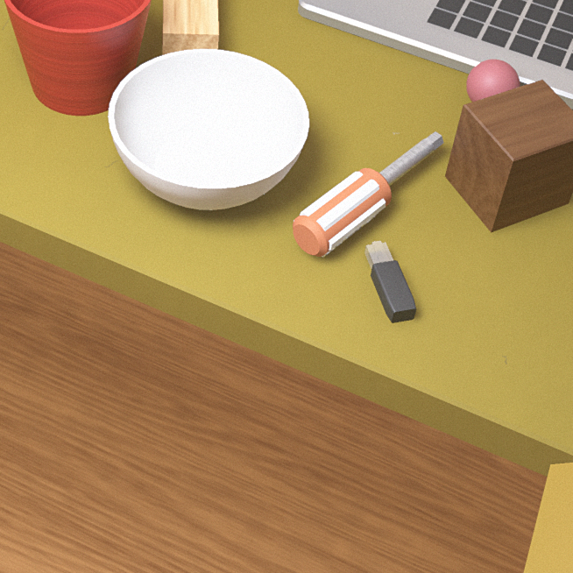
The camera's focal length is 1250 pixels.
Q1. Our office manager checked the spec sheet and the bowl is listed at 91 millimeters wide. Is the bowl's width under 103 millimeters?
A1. yes

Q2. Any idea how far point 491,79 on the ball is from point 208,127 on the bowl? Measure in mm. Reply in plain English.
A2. I get 146 millimeters.

